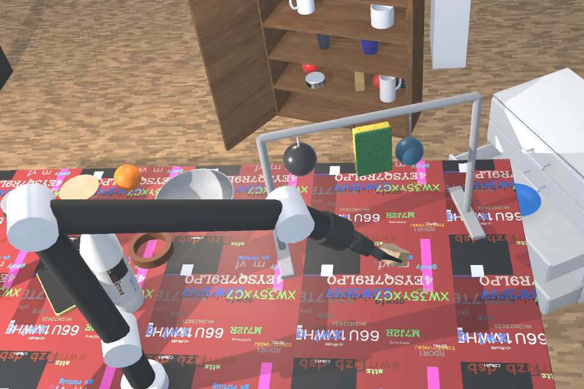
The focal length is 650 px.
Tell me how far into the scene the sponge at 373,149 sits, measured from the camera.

1.25 meters

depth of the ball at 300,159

1.24 meters

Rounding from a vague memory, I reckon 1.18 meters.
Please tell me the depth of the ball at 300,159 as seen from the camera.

1.24 meters

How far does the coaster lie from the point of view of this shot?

1.68 meters

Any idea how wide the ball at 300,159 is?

0.06 meters

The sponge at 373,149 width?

0.07 meters

